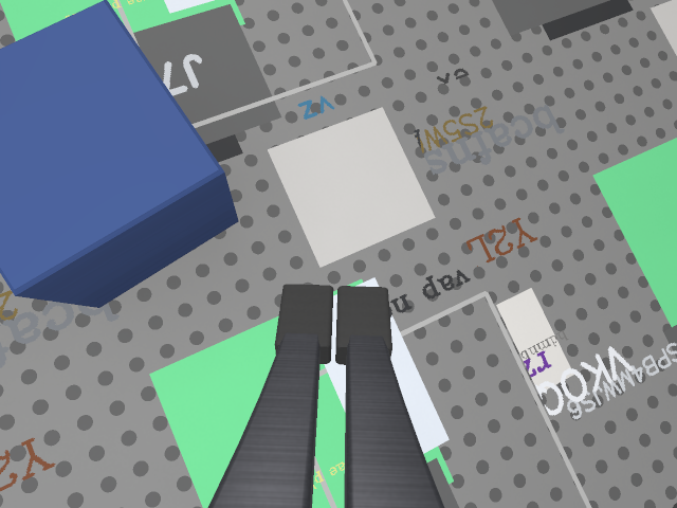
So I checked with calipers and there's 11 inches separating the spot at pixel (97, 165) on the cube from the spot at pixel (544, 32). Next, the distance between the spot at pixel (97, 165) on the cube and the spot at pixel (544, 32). 11 inches
